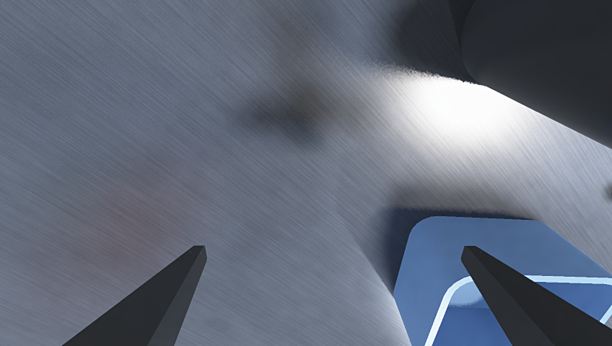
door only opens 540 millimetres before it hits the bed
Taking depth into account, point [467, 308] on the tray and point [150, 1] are 272 millimetres apart.
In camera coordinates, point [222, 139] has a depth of 155 millimetres.
